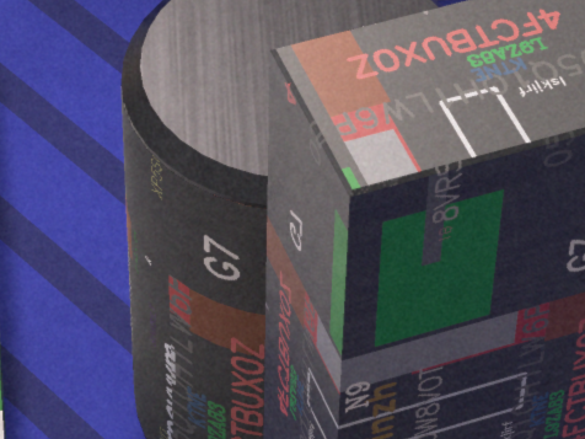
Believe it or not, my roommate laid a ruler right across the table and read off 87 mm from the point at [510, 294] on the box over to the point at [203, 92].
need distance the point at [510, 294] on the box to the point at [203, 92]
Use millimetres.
87
